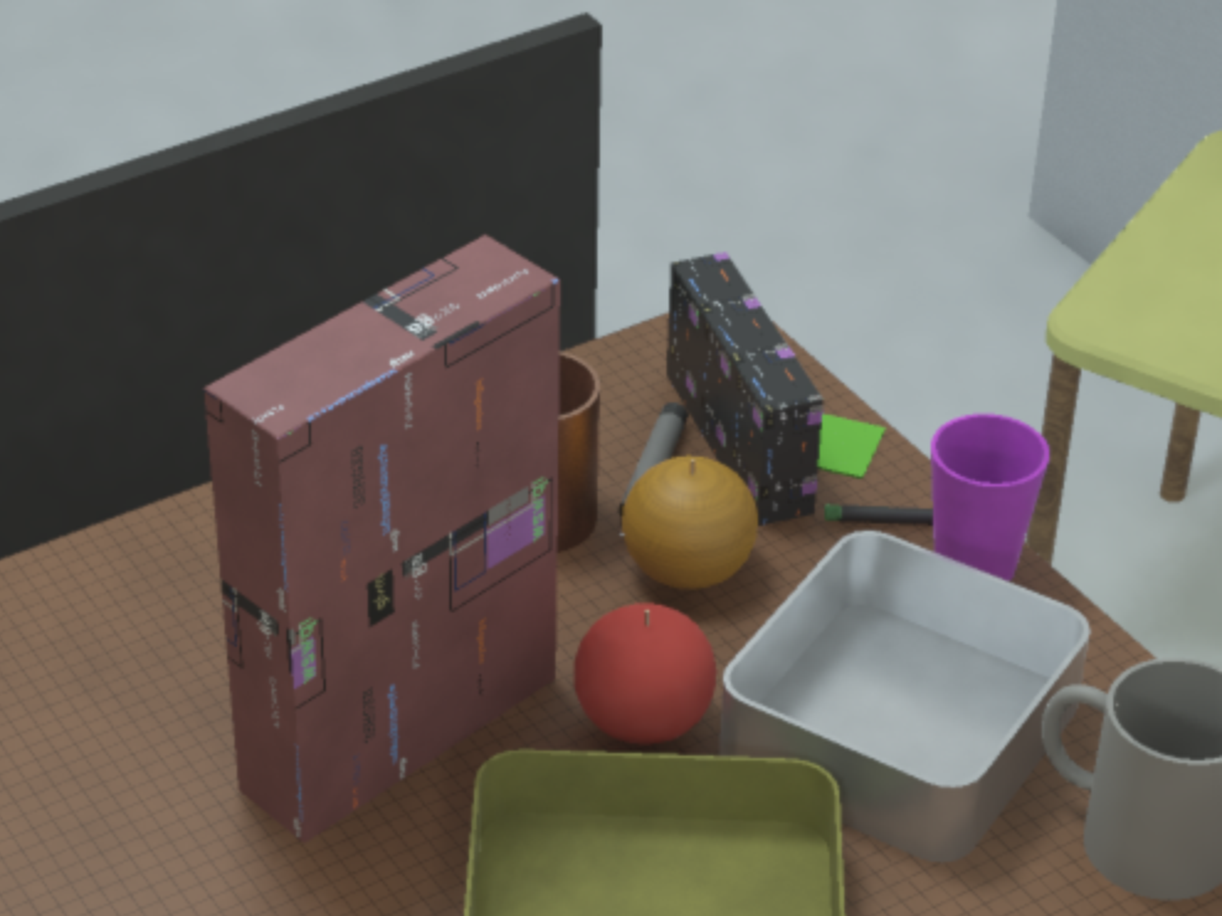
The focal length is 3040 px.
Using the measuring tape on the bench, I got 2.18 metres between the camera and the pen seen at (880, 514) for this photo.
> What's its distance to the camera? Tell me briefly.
From what you told me, 2.18 metres.
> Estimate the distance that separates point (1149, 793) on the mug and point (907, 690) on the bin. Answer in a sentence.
I get 0.23 metres.
